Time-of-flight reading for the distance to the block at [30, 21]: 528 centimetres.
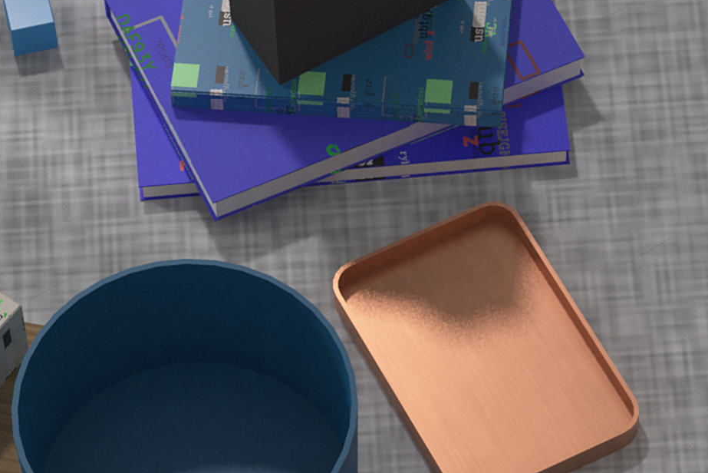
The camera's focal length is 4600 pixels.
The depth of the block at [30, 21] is 528 centimetres.
